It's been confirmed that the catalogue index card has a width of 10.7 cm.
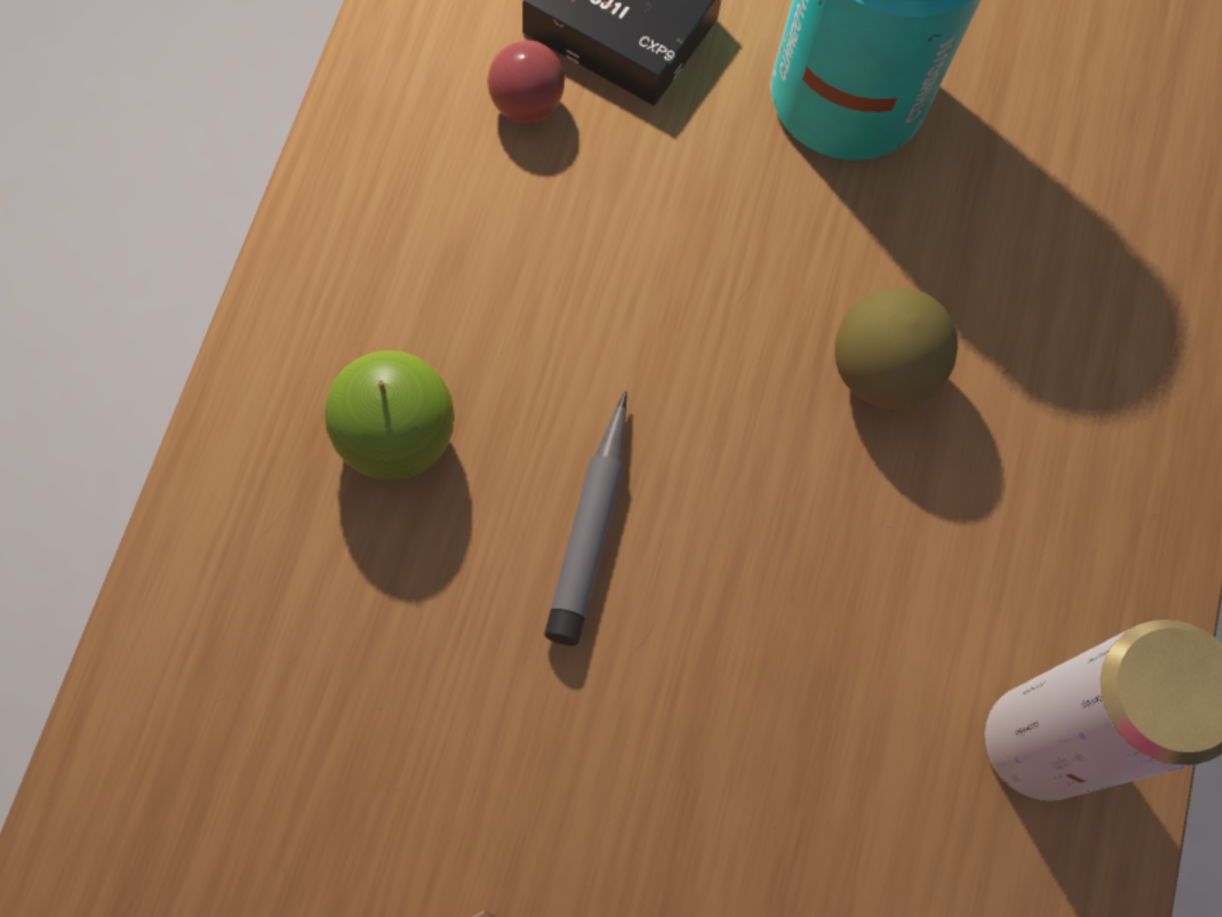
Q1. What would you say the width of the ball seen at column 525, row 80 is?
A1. 3.8 cm

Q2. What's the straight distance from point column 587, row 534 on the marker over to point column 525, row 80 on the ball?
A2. ~23.3 cm

